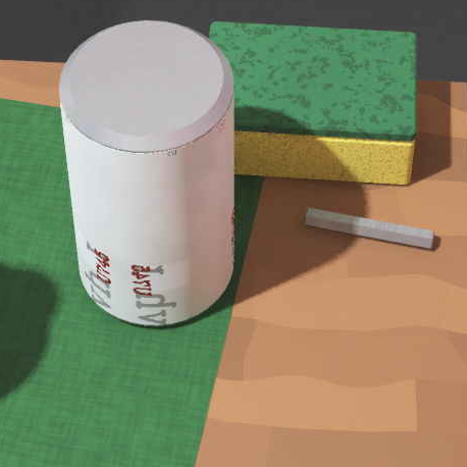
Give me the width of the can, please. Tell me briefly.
Close to 6.4 cm.
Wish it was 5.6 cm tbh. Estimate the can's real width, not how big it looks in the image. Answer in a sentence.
I'd say 6.4 cm.
